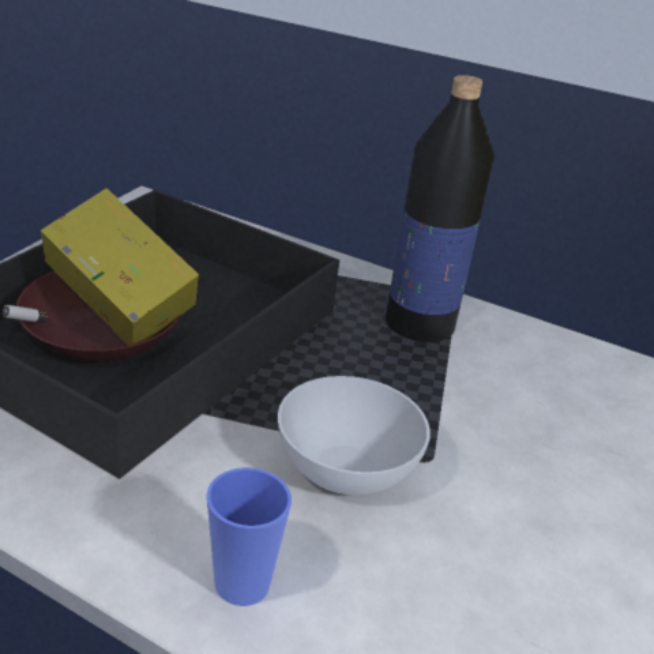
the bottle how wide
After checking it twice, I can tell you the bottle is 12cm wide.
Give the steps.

Actual size = 12.0 cm, as given
So the width is 12.0 cm.
